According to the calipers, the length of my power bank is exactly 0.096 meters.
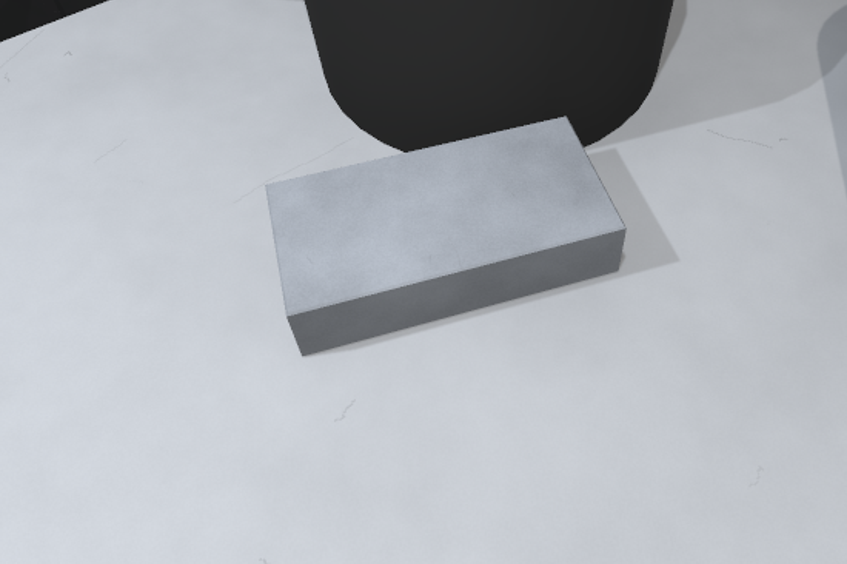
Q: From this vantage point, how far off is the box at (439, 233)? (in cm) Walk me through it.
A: True size ≈ 12.0 cm
Edge pixels: (278, 271), (605, 189)
Apparent size = √((605 − 278)² + (271 − 189)²) = 337 px
Focal length ≈ 790 px
Depth = focal length × true size ÷ apparent size = 790 × 12.0 ÷ 337 = 28.1 cm
